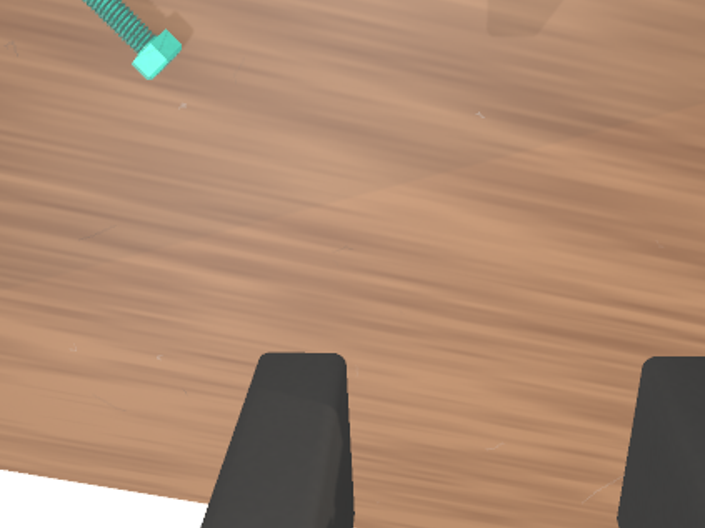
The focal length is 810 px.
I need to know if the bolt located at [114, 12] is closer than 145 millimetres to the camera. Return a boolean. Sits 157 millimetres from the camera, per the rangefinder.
False

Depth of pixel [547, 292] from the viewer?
Depth: 182 millimetres.

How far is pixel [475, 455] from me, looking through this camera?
206 millimetres from the camera.

